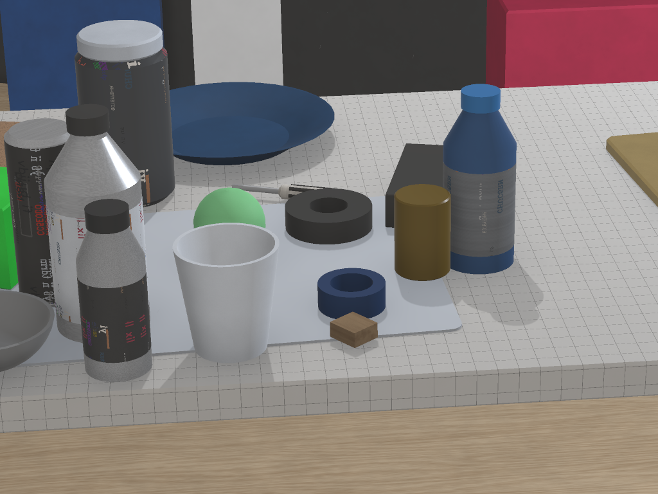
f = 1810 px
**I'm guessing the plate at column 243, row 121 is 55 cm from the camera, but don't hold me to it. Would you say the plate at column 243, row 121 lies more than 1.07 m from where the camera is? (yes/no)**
yes

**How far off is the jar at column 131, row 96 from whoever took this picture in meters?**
~1.48 m

